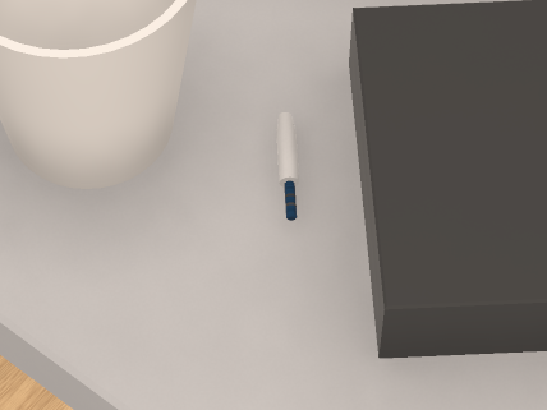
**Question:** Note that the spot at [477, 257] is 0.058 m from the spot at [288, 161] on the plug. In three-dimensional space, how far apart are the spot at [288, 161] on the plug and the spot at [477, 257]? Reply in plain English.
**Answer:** 0.058 m, as you mentioned.

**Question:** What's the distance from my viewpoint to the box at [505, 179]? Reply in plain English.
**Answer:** Depth: 0.443 m.

